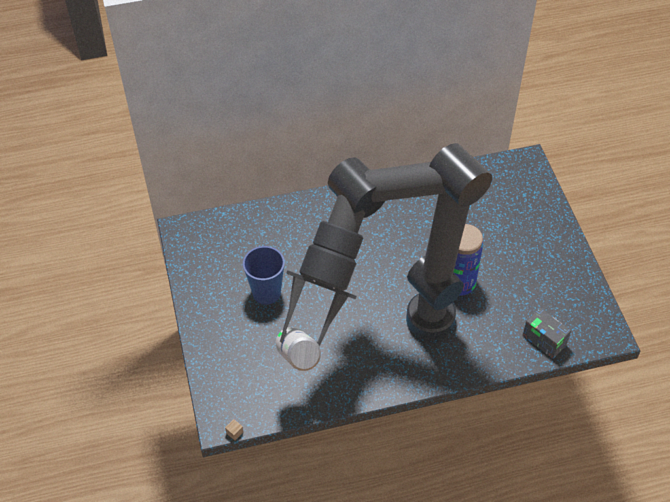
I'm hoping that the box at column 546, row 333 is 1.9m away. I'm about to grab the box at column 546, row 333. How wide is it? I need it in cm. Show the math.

Depth ≈ 189.3 cm
Endpoints: (528, 319), (565, 346)
Apparent size = √((565 − 528)² + (346 − 319)²) = 46 px
Focal length ≈ 1060 px
True size = depth × apparent size / focal length = 189.3 × 46 / 1060 = 8.2 cm
